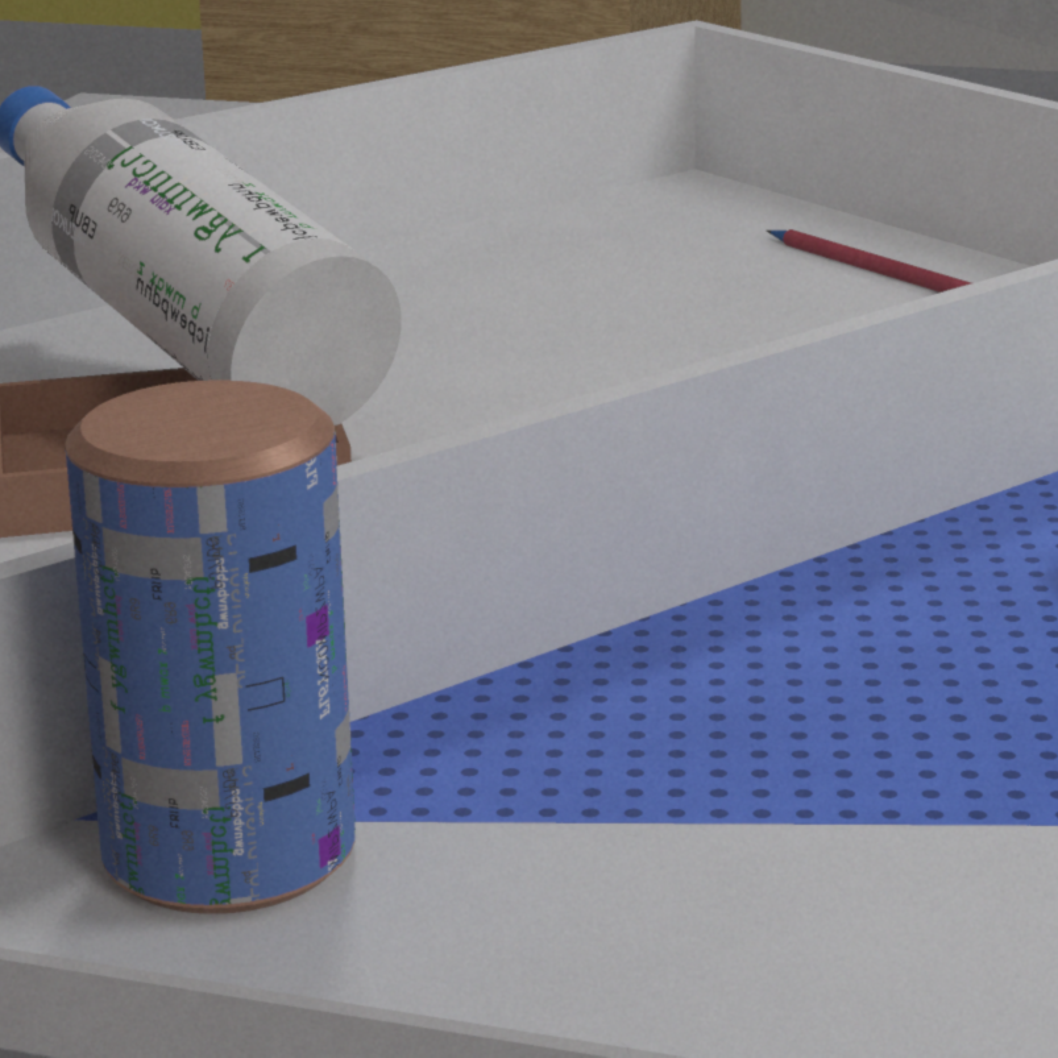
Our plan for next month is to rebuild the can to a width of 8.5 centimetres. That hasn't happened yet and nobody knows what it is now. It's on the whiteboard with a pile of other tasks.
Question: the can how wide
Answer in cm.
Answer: 6.5 centimetres

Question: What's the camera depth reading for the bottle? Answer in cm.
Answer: 92 centimetres

